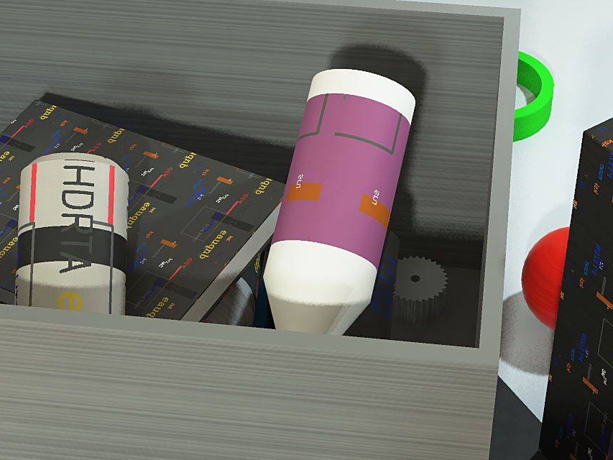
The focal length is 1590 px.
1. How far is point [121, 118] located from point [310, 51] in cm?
14.7cm
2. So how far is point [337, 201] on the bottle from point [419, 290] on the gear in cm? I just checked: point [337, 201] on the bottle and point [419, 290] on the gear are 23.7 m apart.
That 23.7 m doesn't fit this picture. I'd estimate 23.7cm.
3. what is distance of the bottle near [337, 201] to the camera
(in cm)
85.6cm
